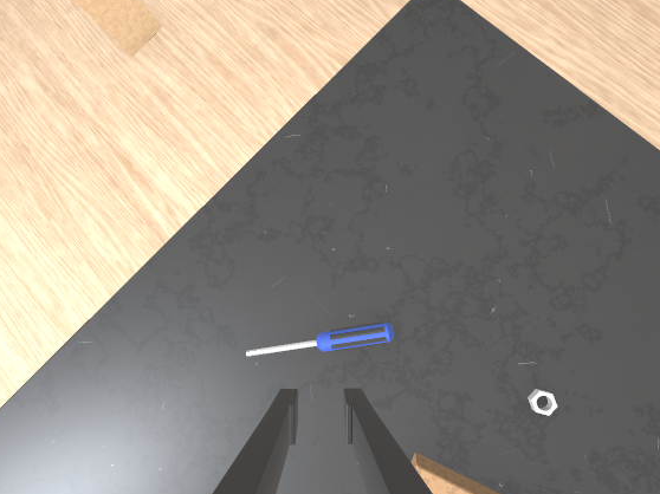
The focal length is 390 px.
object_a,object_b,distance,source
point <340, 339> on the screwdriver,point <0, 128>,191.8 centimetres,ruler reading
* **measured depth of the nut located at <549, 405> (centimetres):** 31.4
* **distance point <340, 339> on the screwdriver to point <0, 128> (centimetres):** 191.8
